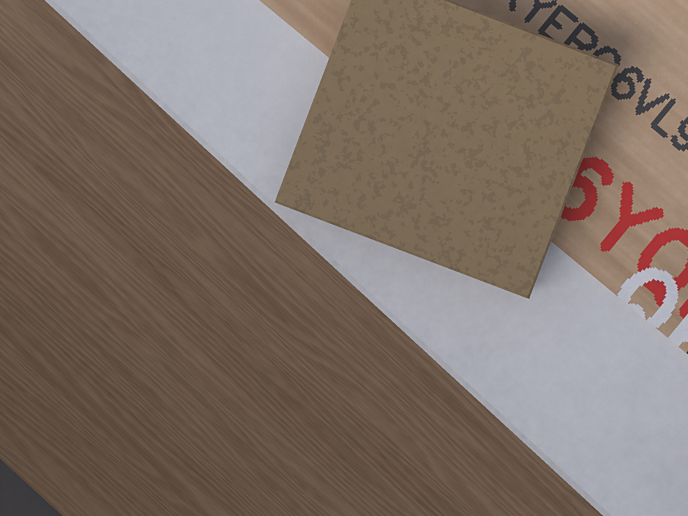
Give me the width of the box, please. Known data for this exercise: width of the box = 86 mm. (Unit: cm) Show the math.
Actual size = 8.6 cm (from the question)
No estimate is needed, so the answer is 8.6 cm.
